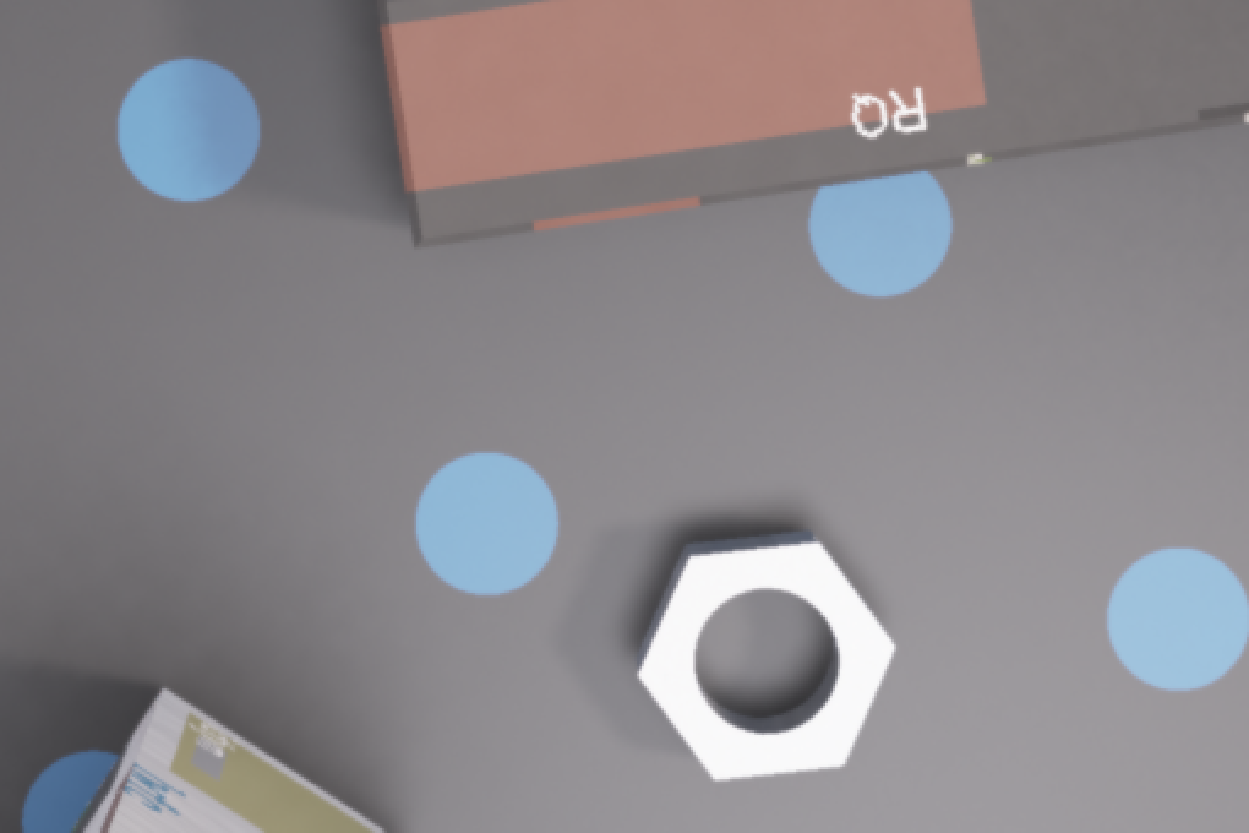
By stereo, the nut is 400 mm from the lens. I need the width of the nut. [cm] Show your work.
Depth = 40.0 cm (from the question)
Edges: (674, 719), (852, 589)
Apparent size = sqrt((852 - 674)**2 + (719 - 589)**2) = 220 px
Focal length ~ 5220 px
Real size = depth * apparent size / focal length = 40.0 * 220 / 5220 = 1.7 cm
